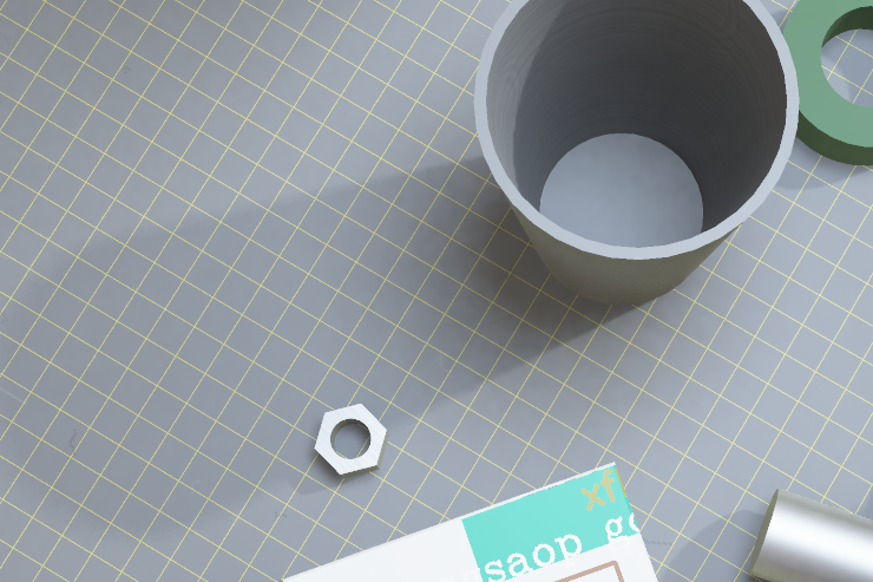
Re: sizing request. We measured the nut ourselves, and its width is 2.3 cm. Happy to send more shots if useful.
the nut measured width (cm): 2.3
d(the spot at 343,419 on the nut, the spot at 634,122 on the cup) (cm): 12.6
